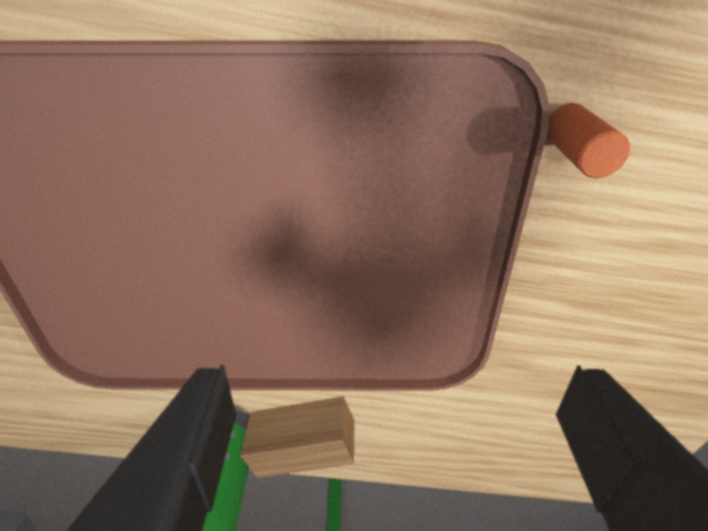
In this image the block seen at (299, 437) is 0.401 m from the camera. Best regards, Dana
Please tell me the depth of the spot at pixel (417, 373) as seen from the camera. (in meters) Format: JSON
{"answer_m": 0.401}
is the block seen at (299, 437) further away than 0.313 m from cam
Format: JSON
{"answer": true}
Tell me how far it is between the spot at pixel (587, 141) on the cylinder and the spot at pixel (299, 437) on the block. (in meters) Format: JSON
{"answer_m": 0.329}
